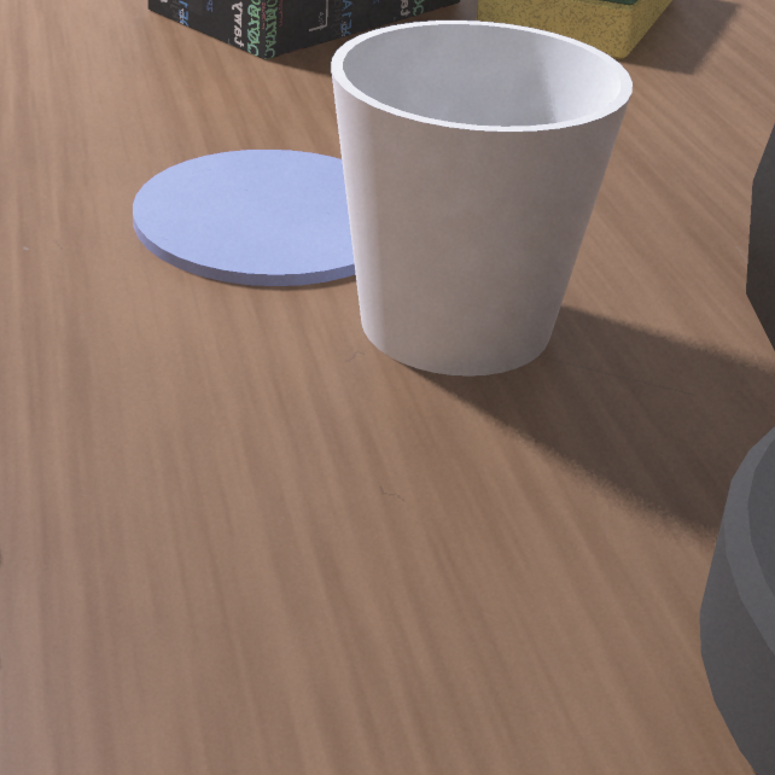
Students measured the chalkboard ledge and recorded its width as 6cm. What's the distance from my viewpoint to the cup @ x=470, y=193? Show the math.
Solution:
Actual span ≈ 6.6 cm
Opposite edges: (348, 211), (602, 180)
Span in pixels = √((602 - 348)² + (211 - 180)²) = 256 px
Focal length ≈ 1370 px
Depth = focal length · actual span / span in pixels = 1370 · 6.6 / 256 = 35.3 cm
